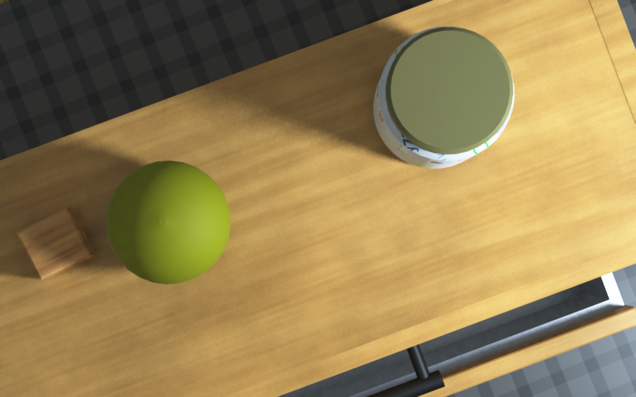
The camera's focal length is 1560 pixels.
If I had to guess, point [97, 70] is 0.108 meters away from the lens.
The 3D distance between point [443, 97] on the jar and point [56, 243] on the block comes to 0.236 meters.
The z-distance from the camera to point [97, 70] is 1.194 meters.
